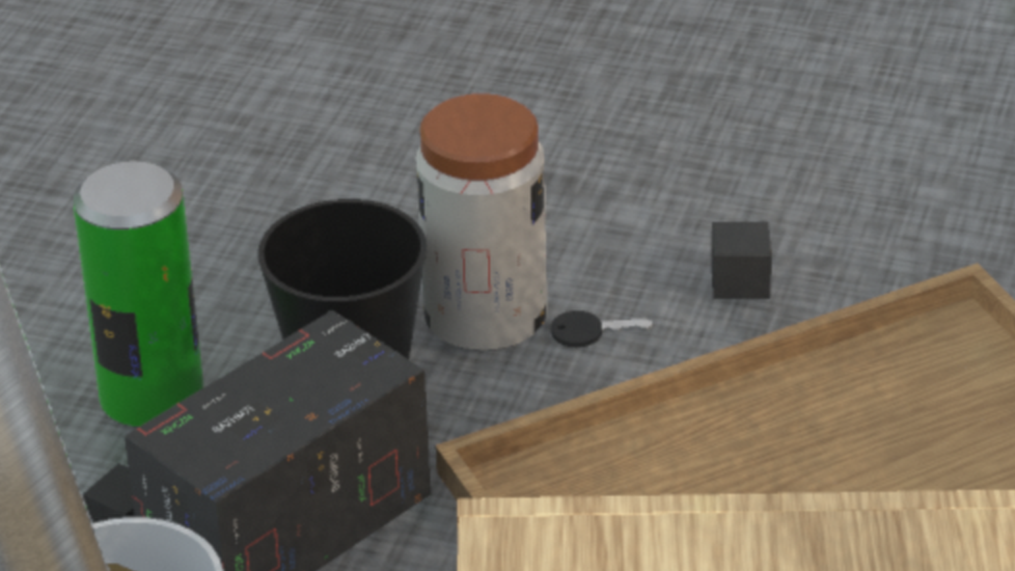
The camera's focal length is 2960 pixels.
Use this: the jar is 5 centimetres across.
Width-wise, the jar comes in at 5 centimetres.
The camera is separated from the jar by 117 centimetres.
